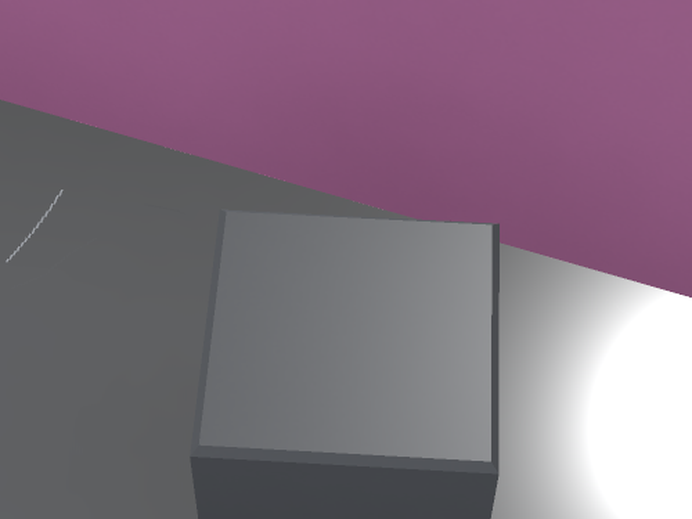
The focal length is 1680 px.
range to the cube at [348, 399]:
8.3 inches.
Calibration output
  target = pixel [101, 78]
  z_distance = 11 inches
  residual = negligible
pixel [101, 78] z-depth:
11 inches.
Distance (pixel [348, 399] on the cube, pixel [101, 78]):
3.5 inches.
